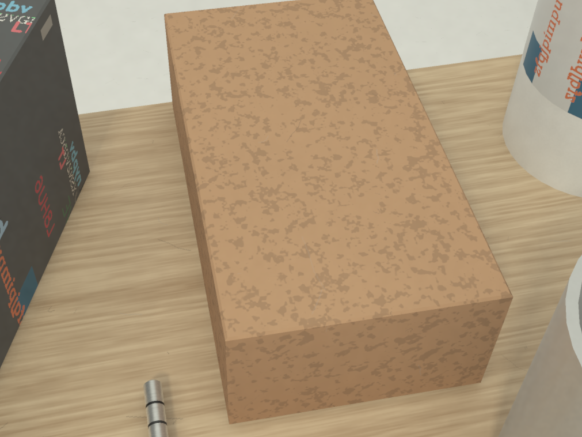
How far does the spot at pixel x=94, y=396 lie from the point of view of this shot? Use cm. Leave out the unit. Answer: 29.8
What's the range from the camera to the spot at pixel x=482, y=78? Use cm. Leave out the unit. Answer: 42.1
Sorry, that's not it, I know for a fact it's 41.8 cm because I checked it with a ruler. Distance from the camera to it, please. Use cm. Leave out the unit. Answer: 41.8
